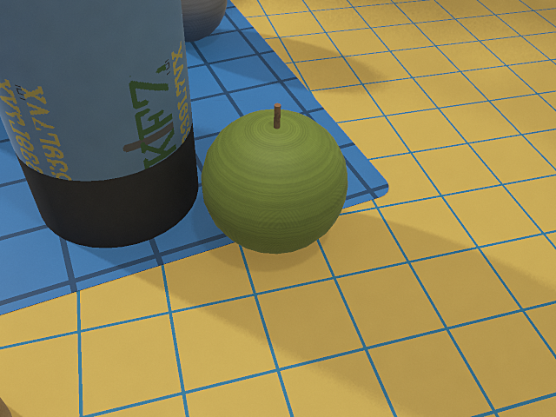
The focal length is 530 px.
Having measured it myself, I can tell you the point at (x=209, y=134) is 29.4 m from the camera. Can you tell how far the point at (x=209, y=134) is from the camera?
Roughly 29.4 cm. The 29.4 m figure must have the wrong number or unit.
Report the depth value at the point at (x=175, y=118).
It's 21.2 cm away.
